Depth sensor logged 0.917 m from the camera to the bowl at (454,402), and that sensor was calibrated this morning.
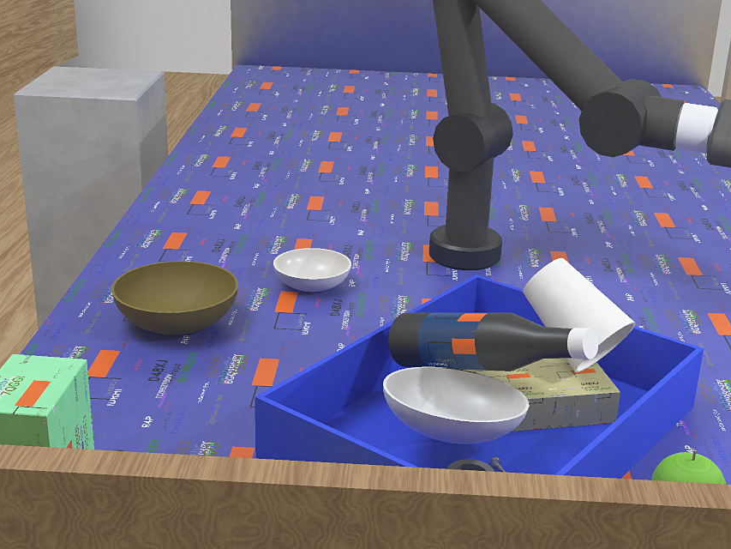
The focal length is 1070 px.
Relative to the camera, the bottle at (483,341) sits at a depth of 0.887 m.
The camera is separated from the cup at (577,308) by 0.94 m.
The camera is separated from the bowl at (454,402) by 0.917 m.
